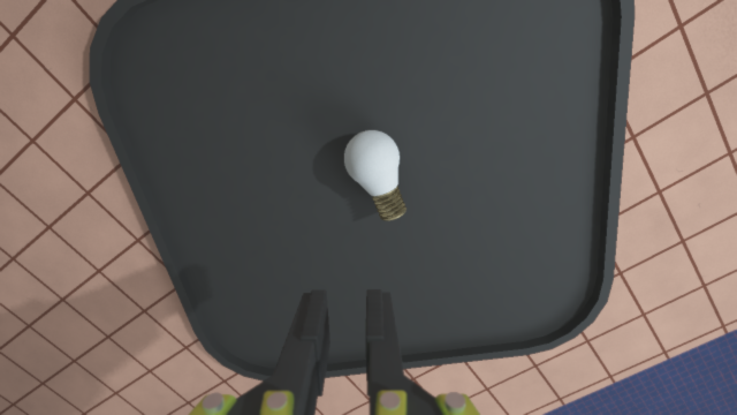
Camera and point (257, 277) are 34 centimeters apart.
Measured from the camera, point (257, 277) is 34 centimeters away.
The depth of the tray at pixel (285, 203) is 31.2 centimeters.
